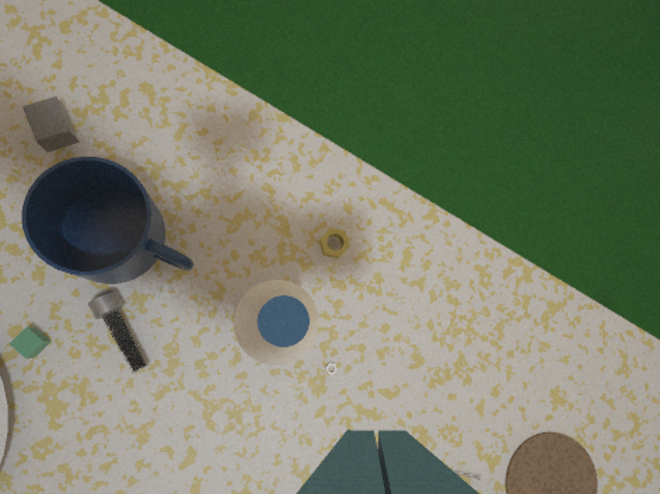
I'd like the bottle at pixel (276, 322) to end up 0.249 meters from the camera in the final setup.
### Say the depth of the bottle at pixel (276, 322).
about 0.298 meters

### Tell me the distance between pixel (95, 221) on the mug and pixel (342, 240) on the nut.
about 0.224 meters

